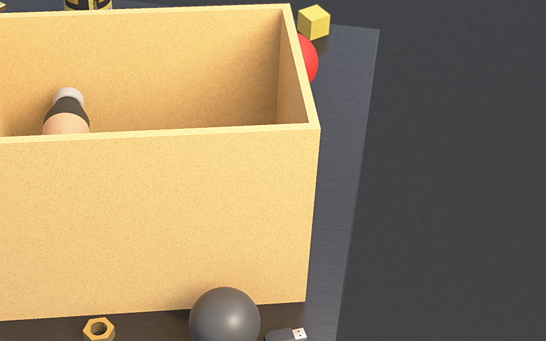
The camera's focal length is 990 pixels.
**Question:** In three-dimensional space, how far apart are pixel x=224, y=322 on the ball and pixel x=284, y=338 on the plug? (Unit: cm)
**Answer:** approximately 7.8 cm

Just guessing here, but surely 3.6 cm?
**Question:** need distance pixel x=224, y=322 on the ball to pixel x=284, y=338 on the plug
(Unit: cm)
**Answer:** approximately 7.8 cm

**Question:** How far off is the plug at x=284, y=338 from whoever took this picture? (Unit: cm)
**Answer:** approximately 93.7 cm

